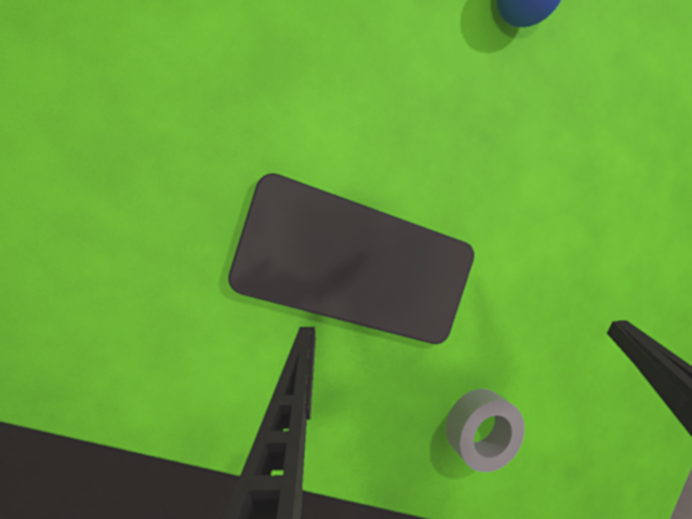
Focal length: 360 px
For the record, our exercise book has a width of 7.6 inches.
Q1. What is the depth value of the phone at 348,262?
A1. 9 inches.

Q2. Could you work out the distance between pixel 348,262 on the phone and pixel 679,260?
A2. 11.9 inches.

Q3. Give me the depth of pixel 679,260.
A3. 12.4 inches.

